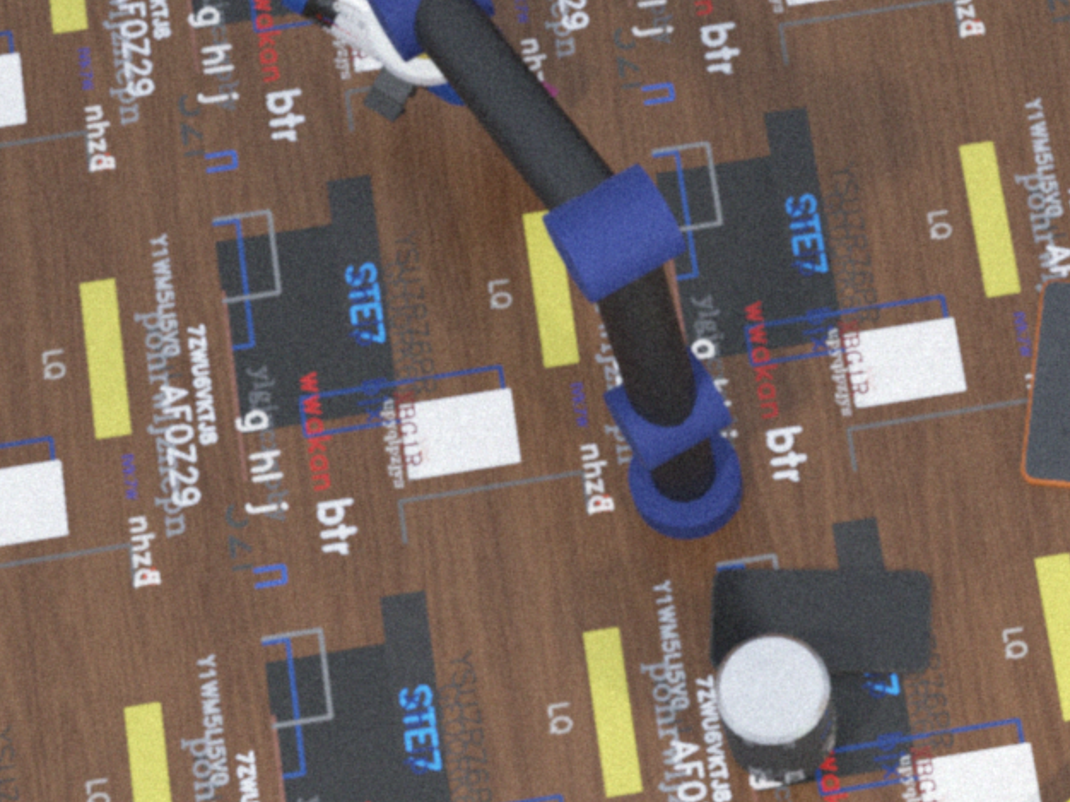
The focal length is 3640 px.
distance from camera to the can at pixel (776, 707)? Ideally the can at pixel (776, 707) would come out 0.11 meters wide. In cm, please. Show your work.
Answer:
Physical span ≈ 7.2 cm
Opposite edges: (722, 721), (832, 694)
Span in the image = √((832 − 722)² + (721 − 694)²) = 113 px
Distance = focal length × physical span ÷ span in the image = 3640 × 7.2 ÷ 113 = 231.9 cm
